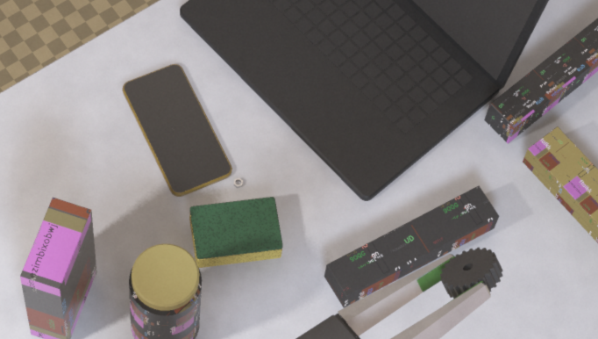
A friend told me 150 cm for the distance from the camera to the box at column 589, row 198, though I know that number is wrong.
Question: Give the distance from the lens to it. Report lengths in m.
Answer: Approximately 2.09 m.

